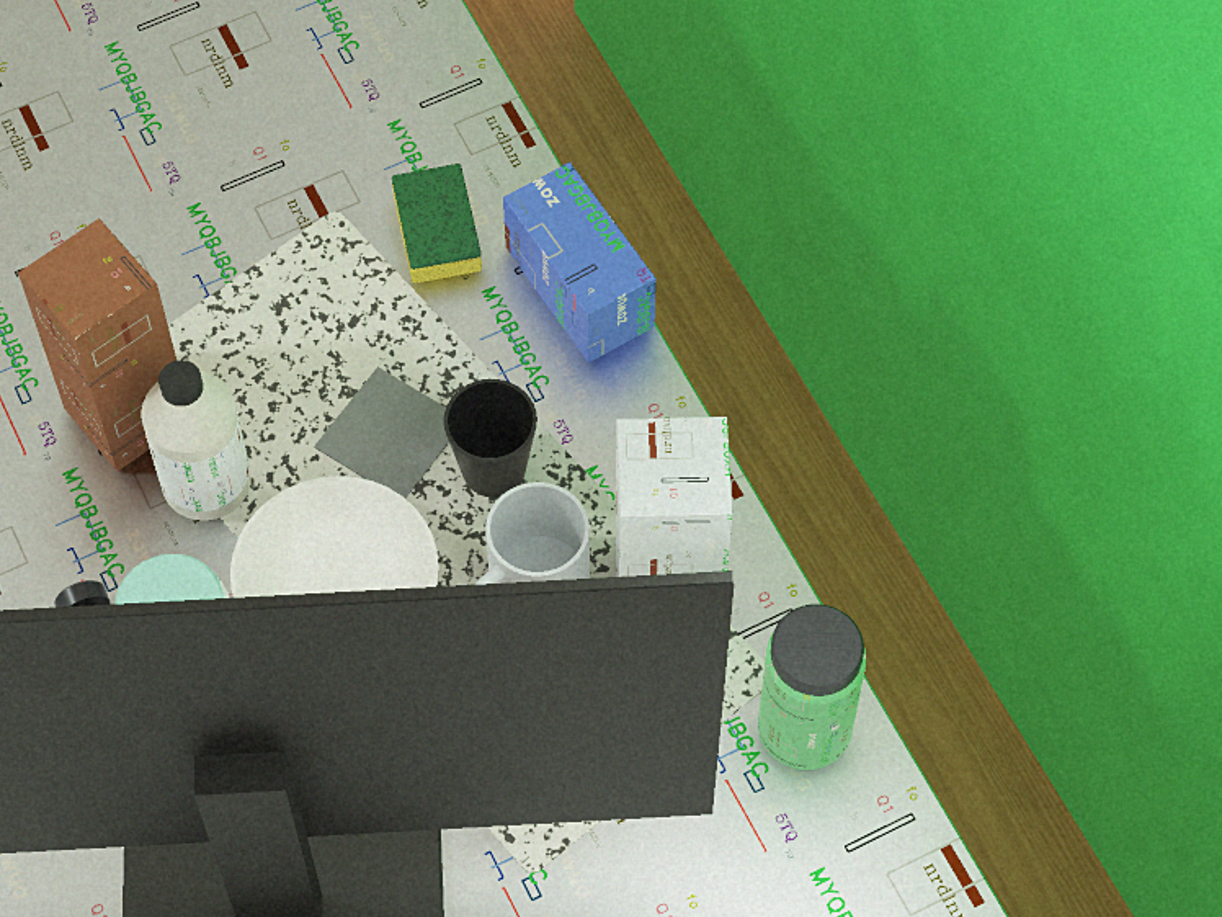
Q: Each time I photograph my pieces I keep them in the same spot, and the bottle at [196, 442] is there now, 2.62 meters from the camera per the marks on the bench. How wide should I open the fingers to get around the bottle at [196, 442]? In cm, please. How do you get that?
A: Depth = 262.0 cm, as given
Opposite edges: (151, 452), (239, 427)
Size in the image = sqrt((239 - 151)**2 + (452 - 427)**2) = 91 px
Focal length ~ 2900 px
Real size = depth * size in the image / focal length = 262.0 * 91 / 2900 = 8.2 cm
